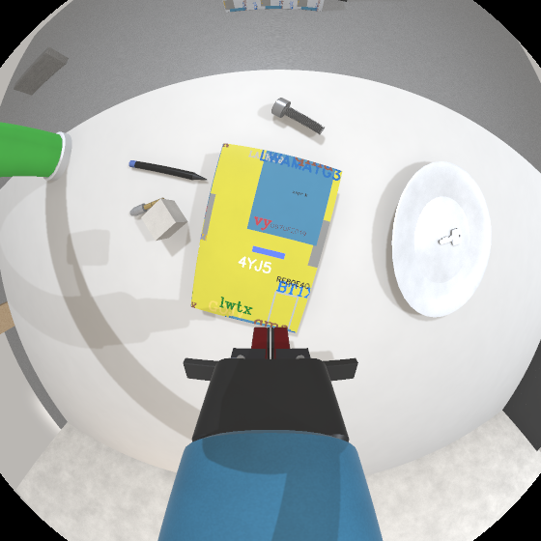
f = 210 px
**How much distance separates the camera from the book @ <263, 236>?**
7.9 in

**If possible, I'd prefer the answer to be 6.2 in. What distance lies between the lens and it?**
7.9 in

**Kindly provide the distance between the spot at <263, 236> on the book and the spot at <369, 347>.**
8.4 in

